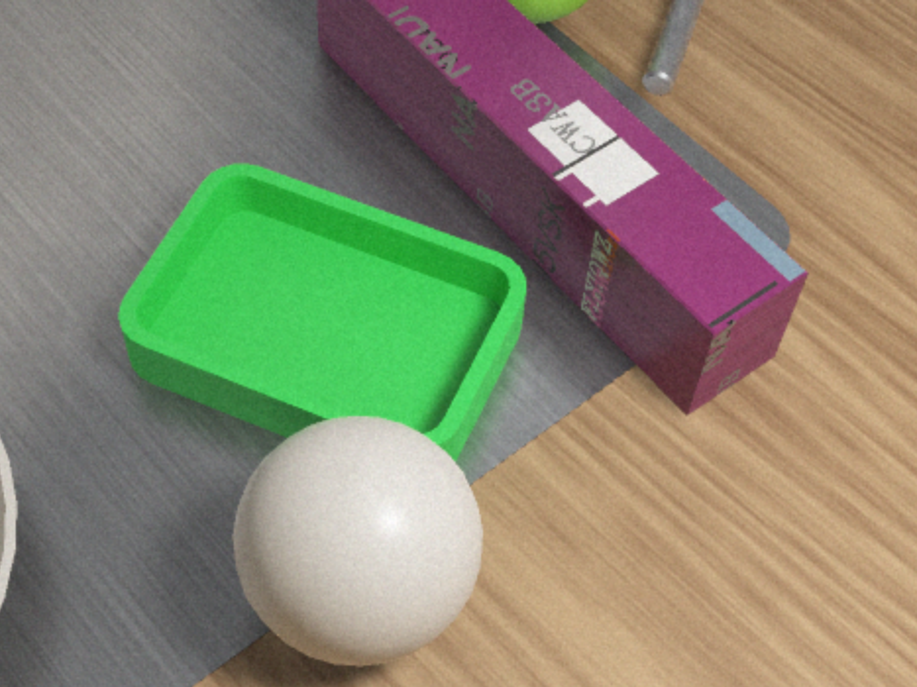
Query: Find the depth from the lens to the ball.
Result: approximately 36.8 centimeters
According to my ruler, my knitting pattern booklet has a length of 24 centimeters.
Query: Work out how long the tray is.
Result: approximately 11.4 centimeters
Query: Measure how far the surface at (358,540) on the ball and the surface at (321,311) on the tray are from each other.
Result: approximately 12.9 centimeters
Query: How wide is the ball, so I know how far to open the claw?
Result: approximately 6.3 centimeters
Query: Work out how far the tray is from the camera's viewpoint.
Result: approximately 47.7 centimeters
